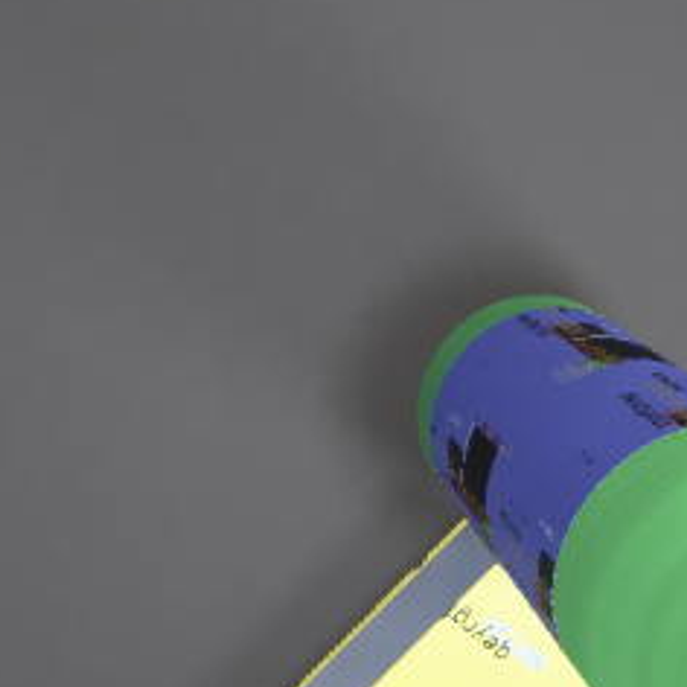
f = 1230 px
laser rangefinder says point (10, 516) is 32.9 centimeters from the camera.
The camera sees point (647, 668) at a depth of 20.9 centimeters.
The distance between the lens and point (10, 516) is 32.9 centimeters.
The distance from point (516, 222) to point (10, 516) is 15.4 centimeters.
